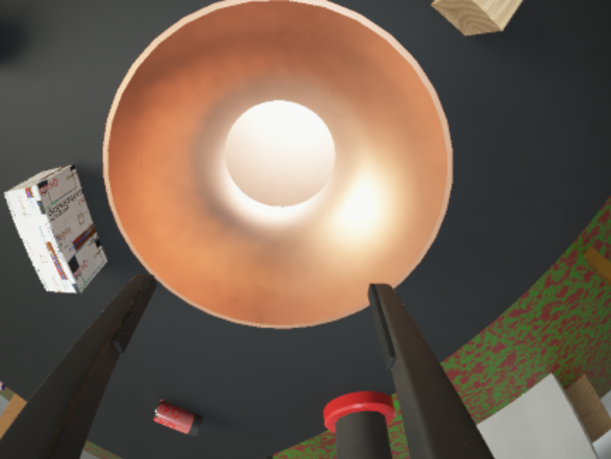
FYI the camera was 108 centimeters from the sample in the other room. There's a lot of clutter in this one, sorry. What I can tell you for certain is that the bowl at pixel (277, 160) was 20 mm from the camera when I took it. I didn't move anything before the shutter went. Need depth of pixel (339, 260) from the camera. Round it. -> 21 centimeters.
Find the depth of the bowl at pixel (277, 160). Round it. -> 20 mm can't be right. It looks like about 20 centimeters.
